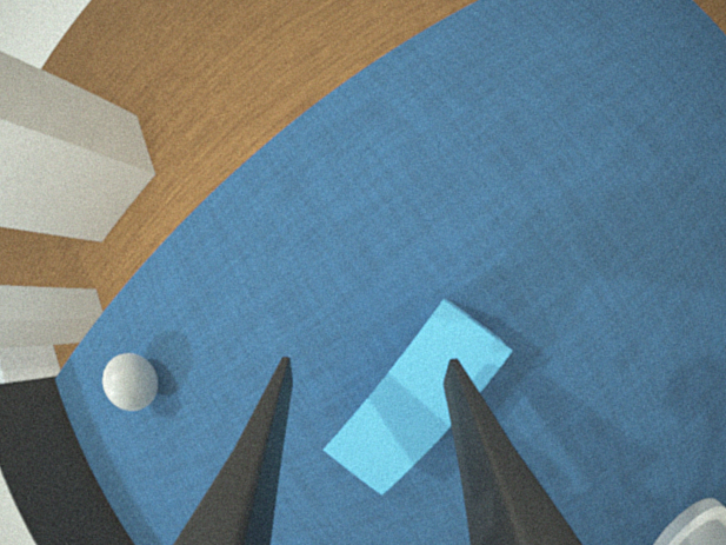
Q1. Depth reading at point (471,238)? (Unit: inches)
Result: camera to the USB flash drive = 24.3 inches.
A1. 8.4

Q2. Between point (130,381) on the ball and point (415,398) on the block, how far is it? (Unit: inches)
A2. 9.5

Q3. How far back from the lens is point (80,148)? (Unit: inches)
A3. 33.8

